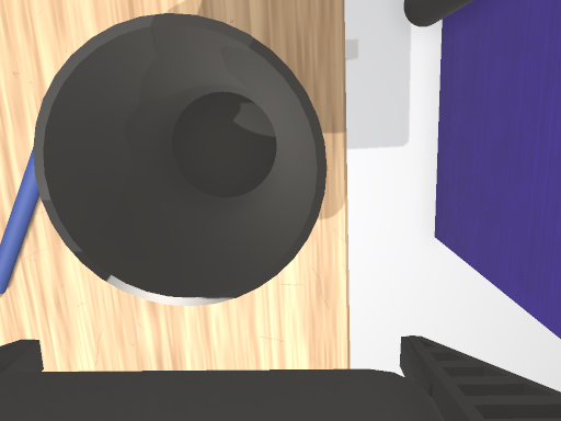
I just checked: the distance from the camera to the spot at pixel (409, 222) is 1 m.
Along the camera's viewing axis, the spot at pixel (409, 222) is 1 m out.
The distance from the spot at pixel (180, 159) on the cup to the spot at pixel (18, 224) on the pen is 0.097 m.
